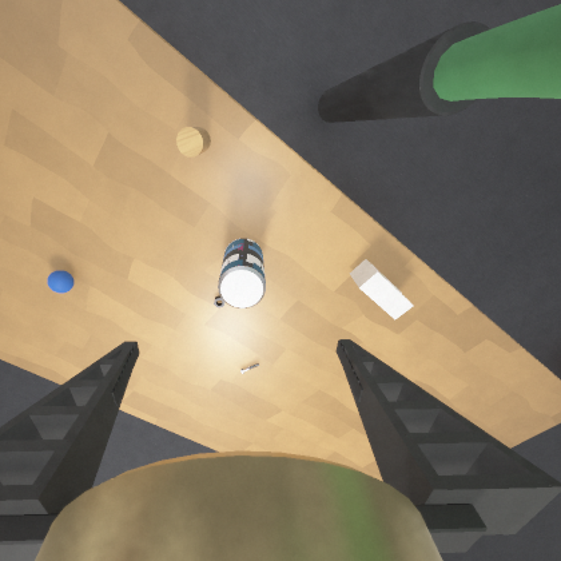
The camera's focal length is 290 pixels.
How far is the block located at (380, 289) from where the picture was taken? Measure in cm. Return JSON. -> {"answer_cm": 49.7}
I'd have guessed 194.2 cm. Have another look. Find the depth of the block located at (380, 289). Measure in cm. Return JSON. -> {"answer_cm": 49.7}
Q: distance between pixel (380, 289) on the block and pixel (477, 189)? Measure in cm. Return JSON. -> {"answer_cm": 89.7}
